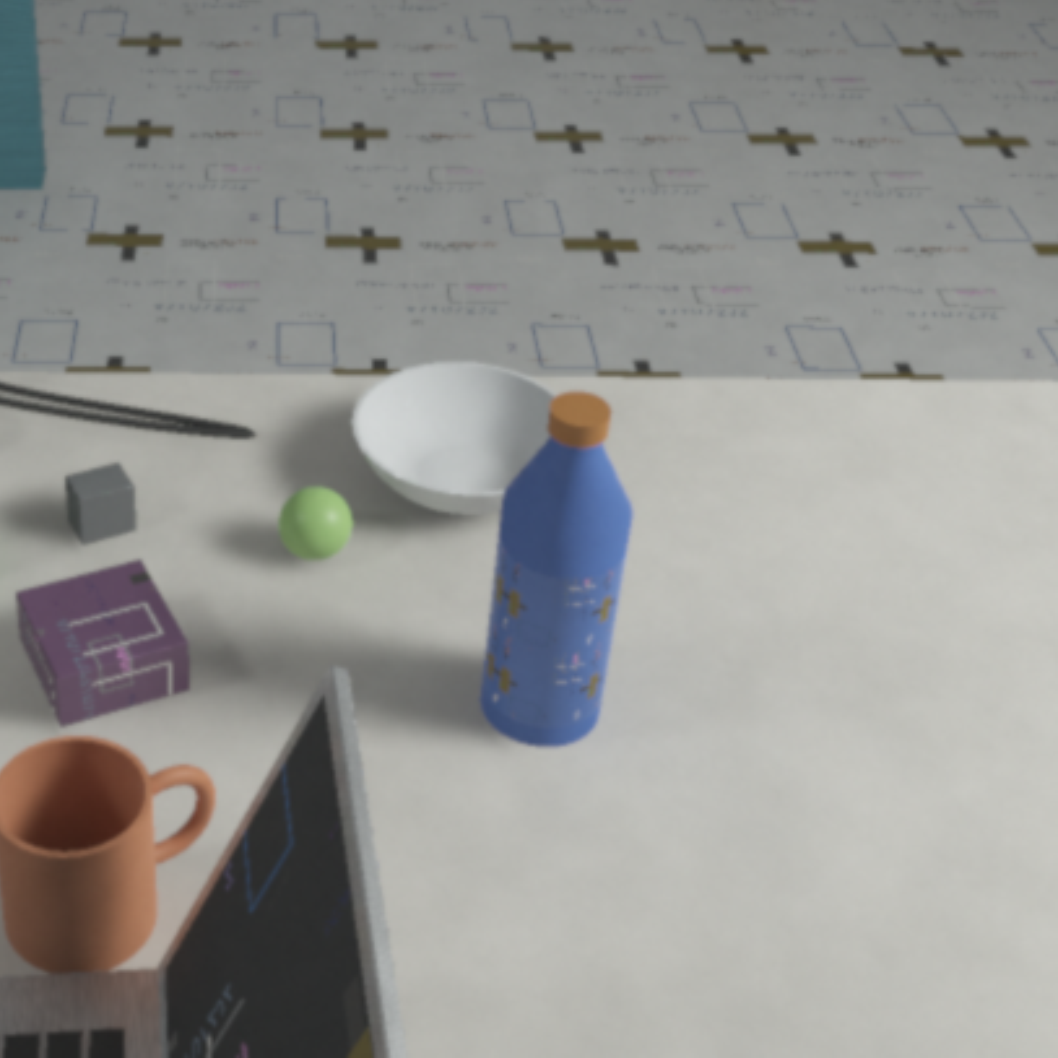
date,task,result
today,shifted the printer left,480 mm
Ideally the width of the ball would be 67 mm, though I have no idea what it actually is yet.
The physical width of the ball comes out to 42 mm.
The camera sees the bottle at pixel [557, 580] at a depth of 902 mm.
